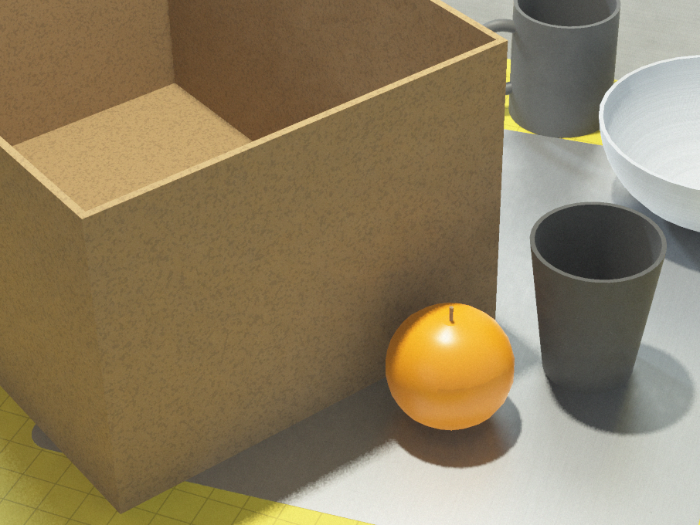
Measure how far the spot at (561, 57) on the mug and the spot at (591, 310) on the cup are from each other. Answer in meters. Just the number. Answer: 0.314
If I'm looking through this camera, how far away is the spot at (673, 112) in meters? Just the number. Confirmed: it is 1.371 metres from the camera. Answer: 1.371
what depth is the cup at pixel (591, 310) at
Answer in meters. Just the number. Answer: 1.107
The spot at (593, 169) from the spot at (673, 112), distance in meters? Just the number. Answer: 0.076
